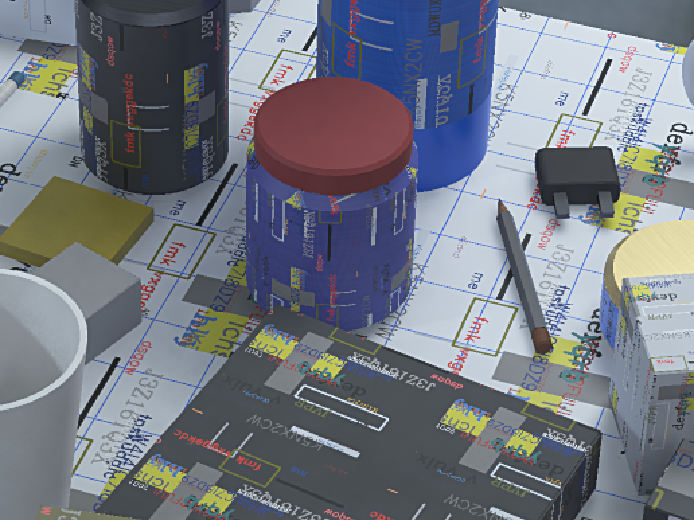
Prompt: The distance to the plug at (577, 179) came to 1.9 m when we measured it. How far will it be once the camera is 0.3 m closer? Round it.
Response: 1.6 m.

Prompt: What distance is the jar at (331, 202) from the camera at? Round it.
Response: About 1.7 m.

